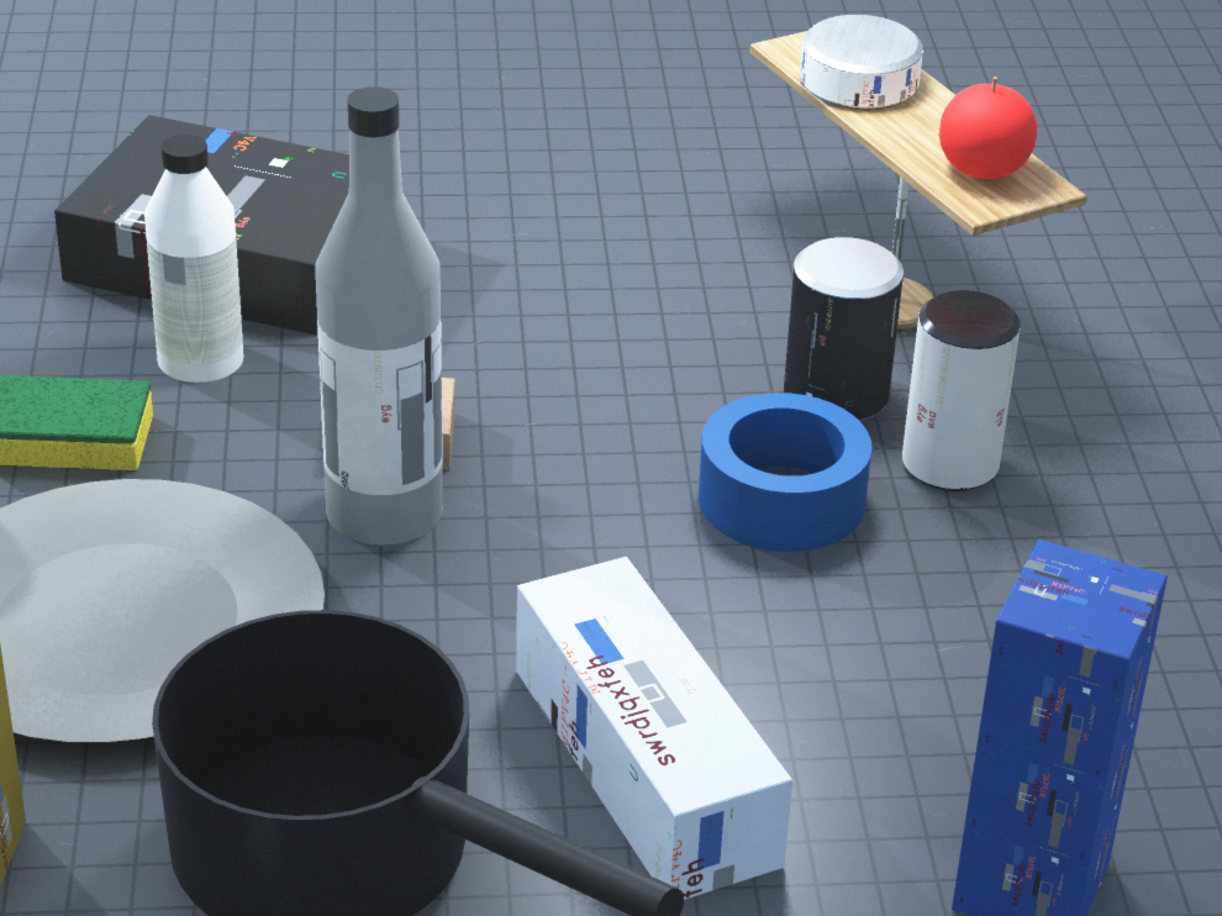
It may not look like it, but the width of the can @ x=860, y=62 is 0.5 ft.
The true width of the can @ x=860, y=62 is 0.5 ft.
